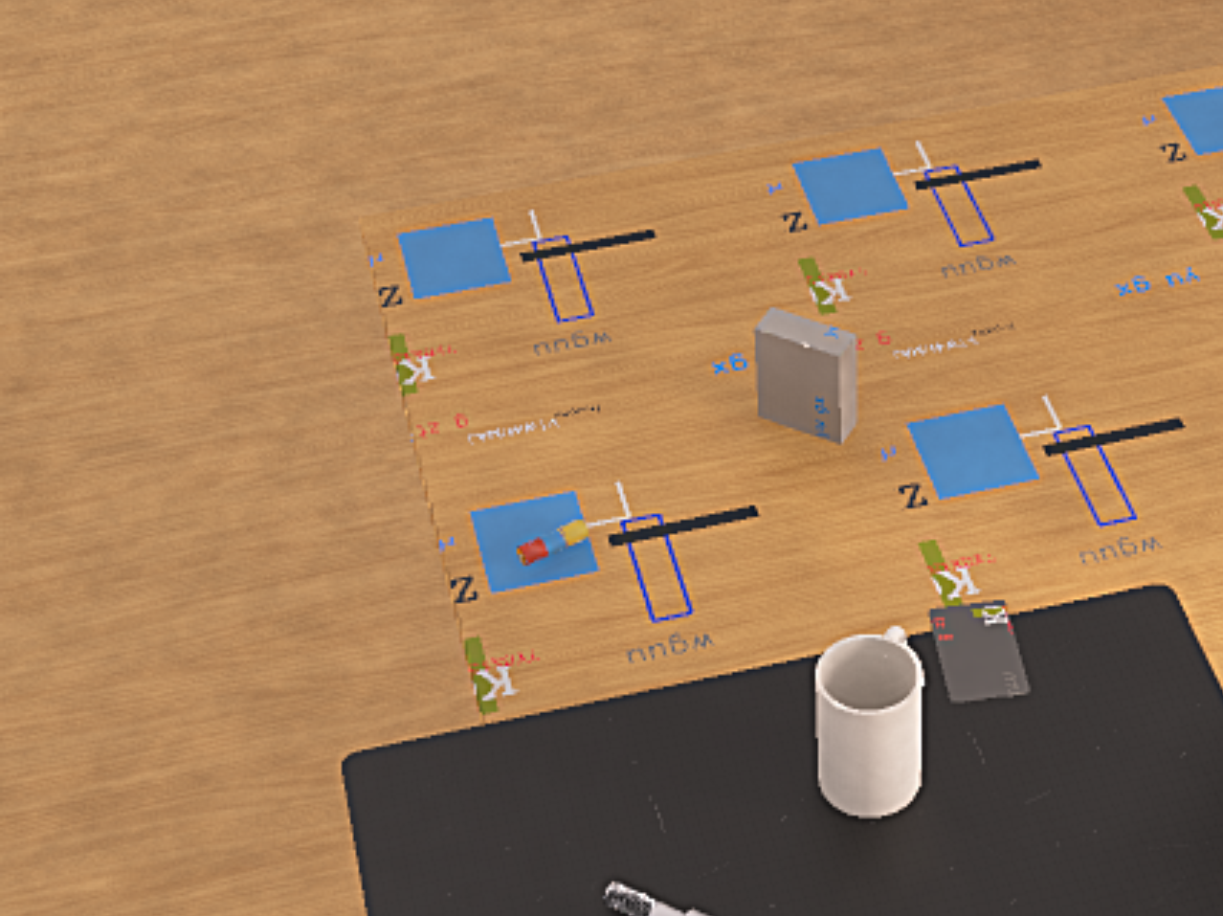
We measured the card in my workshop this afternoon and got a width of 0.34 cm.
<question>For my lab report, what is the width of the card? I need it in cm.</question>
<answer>I think there's been a mix-up: it looks like 5 cm, not 0.34 cm.</answer>
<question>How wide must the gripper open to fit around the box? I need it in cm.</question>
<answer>8 cm</answer>
